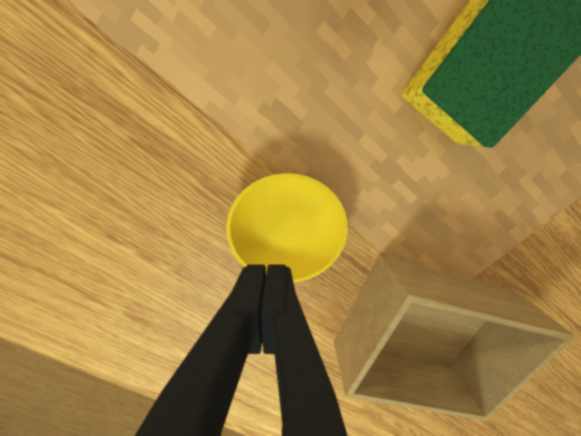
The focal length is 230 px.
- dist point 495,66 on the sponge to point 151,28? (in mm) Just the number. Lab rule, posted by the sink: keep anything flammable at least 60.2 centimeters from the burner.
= 221
